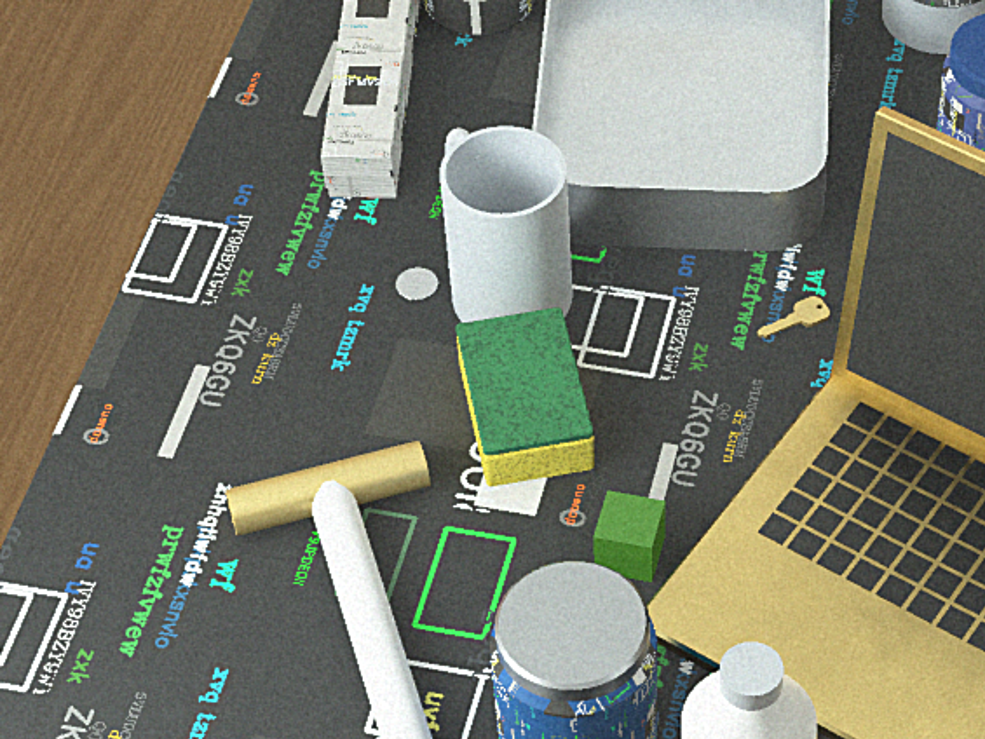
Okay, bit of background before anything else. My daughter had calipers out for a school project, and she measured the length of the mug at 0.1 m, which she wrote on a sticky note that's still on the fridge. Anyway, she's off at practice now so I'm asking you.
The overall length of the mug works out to 0.1 m.
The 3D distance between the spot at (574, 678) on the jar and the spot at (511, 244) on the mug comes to 0.3 m.
